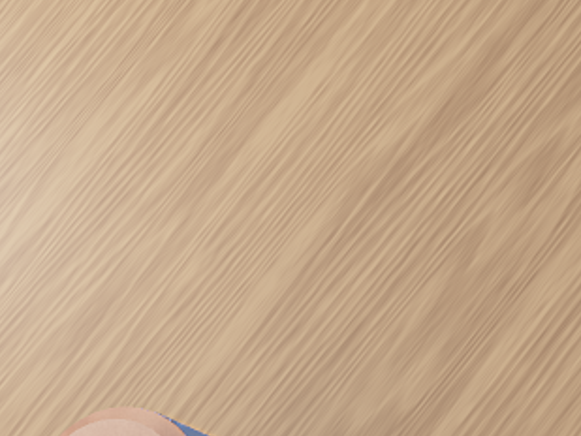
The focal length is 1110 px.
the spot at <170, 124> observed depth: 487 mm.
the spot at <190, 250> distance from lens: 460 mm.
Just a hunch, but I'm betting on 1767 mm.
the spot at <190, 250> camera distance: 460 mm.
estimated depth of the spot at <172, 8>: 510 mm.
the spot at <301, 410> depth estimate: 417 mm.
